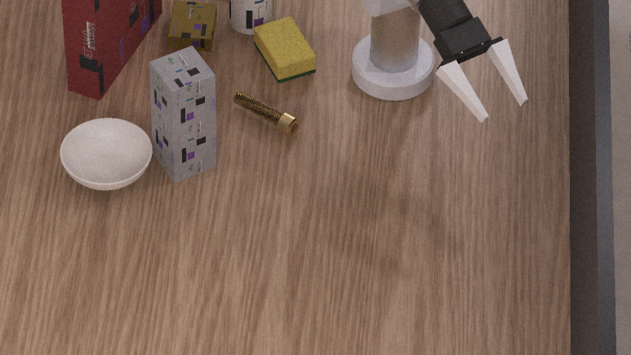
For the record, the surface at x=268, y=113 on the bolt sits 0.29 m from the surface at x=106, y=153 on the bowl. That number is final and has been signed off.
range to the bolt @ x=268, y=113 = 4.18 m
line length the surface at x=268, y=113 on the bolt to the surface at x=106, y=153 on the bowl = 0.29 m
